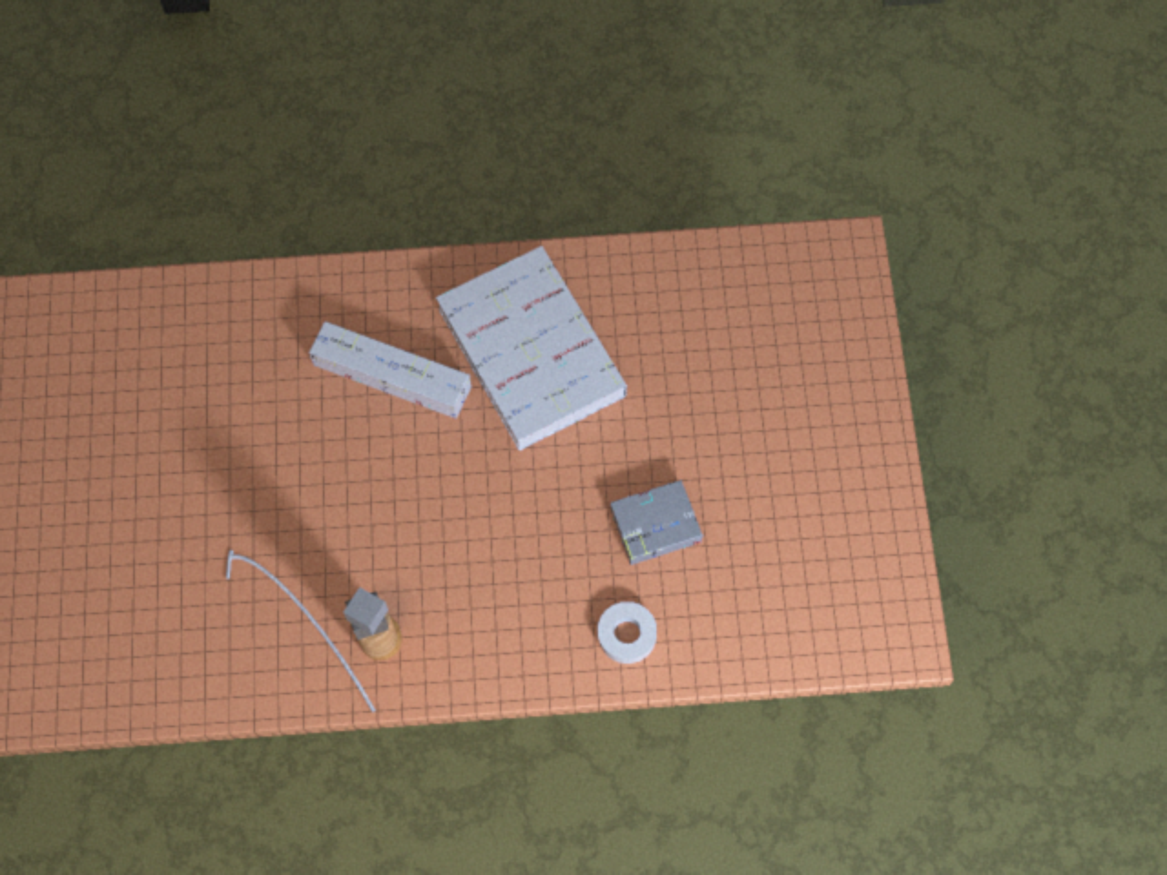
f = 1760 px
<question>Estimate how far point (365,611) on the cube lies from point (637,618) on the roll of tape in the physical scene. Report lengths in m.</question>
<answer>0.33 m</answer>
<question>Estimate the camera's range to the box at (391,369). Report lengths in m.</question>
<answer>2.12 m</answer>
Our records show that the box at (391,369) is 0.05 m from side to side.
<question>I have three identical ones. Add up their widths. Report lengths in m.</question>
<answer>0.15 m</answer>
